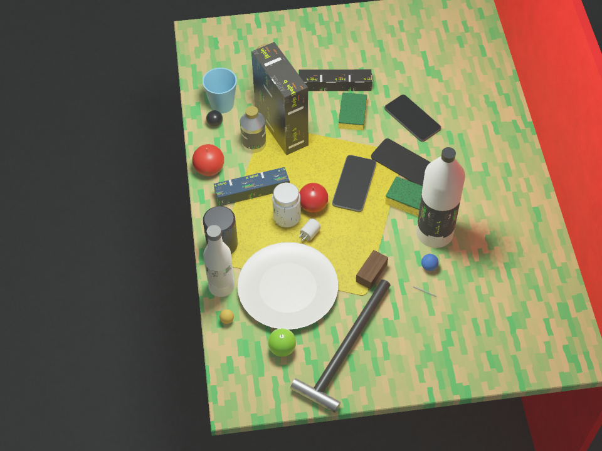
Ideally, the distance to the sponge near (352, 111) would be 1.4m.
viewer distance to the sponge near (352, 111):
2.7m
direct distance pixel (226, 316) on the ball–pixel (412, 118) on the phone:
0.7m
